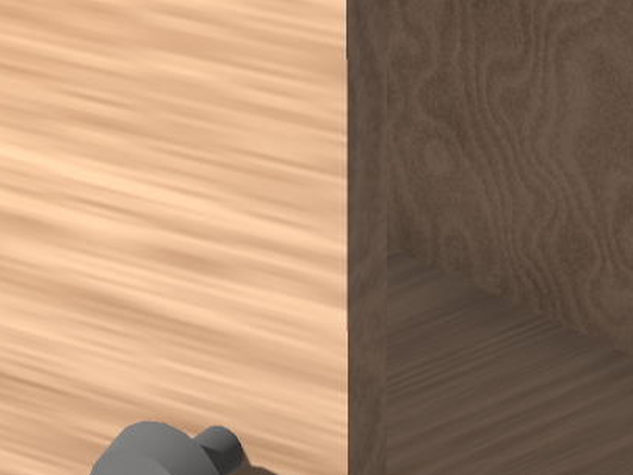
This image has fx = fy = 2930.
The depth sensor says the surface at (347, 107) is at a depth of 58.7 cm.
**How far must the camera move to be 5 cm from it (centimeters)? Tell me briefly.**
That comes to 53.7 cm.

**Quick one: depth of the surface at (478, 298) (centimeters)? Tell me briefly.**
Depth: 133 cm.

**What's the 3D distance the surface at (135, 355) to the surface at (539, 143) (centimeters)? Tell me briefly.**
65.9 cm

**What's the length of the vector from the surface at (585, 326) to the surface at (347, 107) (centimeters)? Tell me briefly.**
Straight line: 71.7 cm.

